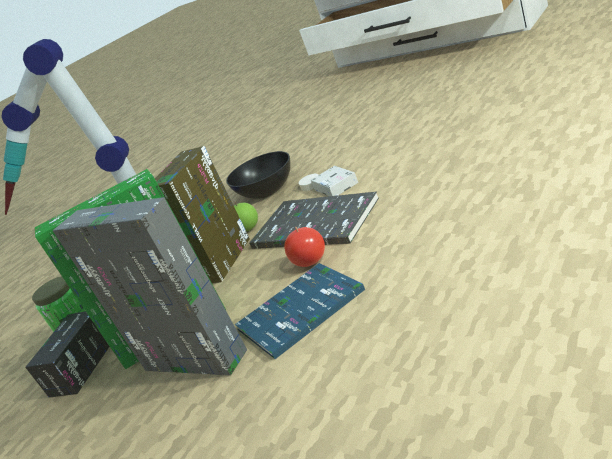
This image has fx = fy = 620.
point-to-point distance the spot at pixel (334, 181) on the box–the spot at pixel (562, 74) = 60.4 cm
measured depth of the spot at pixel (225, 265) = 120.9 cm
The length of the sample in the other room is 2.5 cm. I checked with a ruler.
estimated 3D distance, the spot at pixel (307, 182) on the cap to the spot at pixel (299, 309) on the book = 47.4 cm
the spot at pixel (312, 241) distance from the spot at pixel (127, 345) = 36.2 cm
